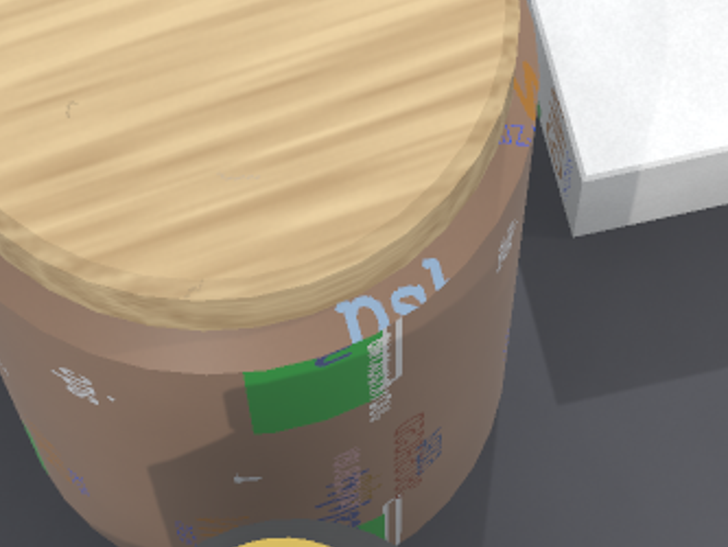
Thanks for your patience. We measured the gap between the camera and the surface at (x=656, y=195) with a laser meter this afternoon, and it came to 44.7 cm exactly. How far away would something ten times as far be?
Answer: 447 cm
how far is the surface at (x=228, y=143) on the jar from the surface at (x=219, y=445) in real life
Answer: 5.7 cm
